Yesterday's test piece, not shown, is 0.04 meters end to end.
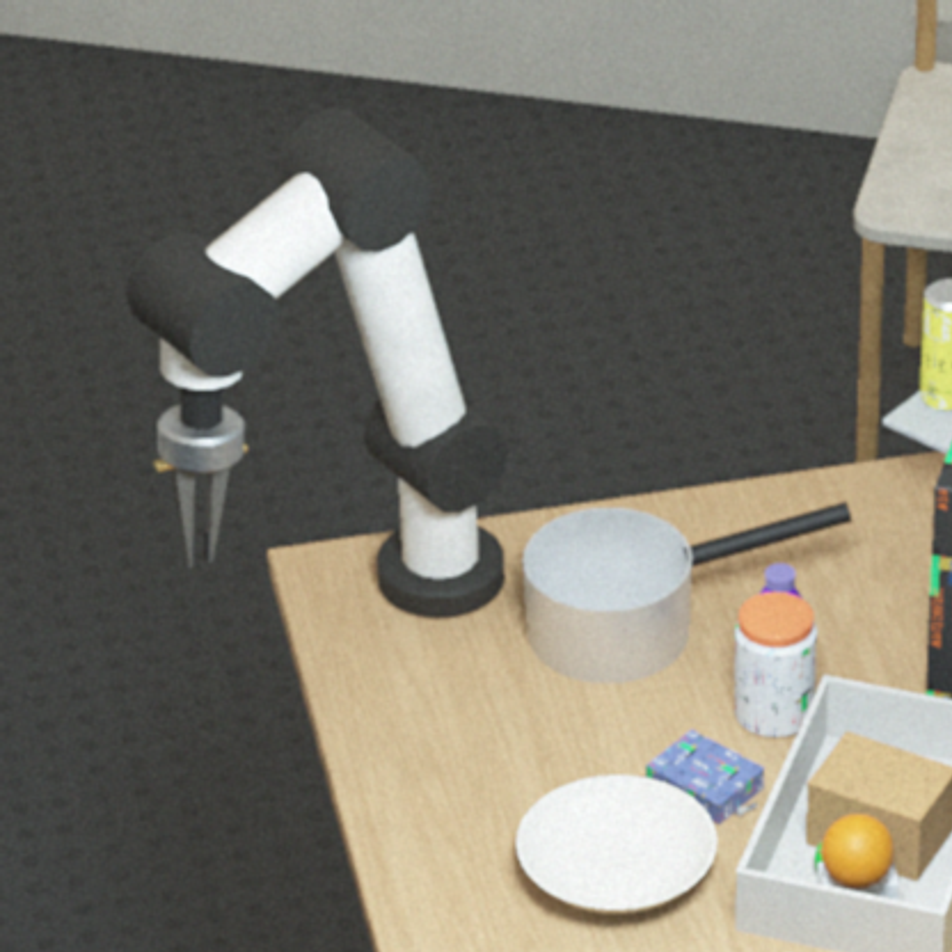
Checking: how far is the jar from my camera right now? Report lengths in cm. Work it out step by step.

Real size: about 14.2 cm
Opposite edges: (775, 593), (775, 735)
Size in pixels = 735 - 593 = 142 px
Focal length: about 4500 px
Depth = focal length * real size / size in pixels = 4500 * 14.2 / 142 = 450.0 cm
